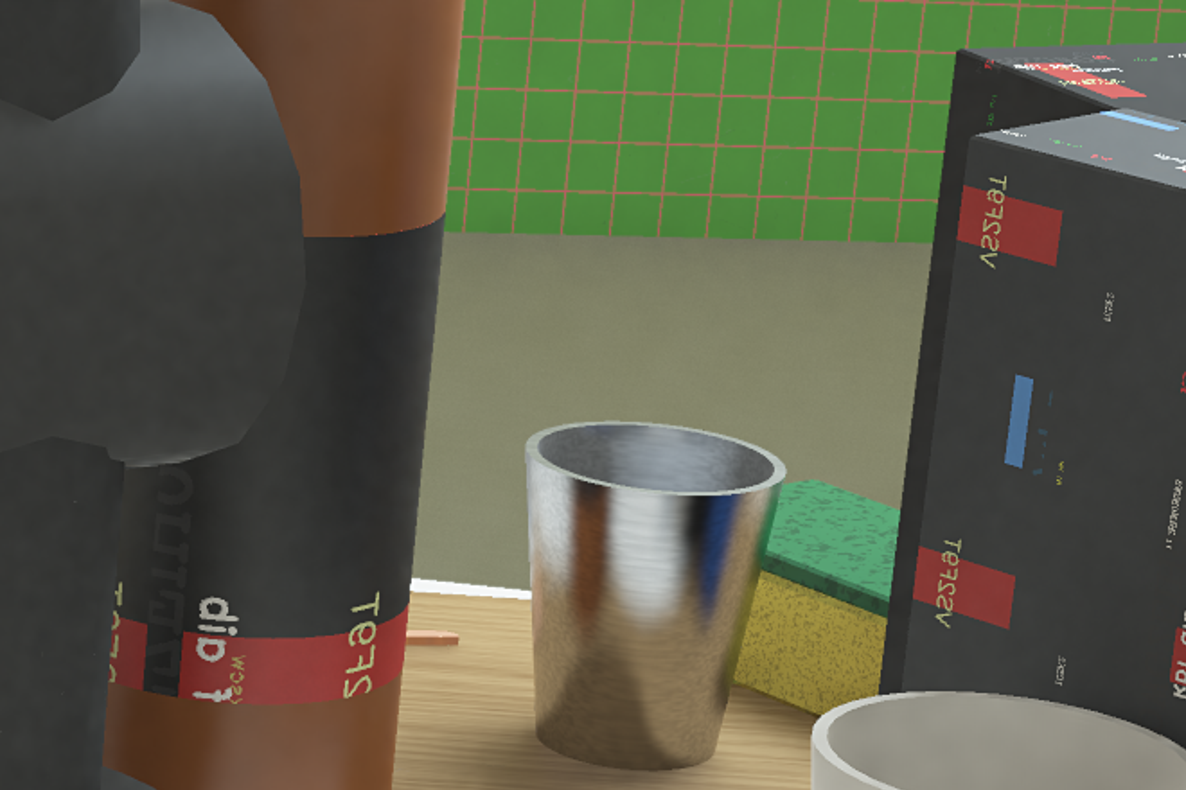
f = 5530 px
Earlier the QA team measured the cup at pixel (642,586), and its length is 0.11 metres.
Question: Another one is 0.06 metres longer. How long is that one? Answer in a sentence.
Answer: That comes to 0.17 metres.

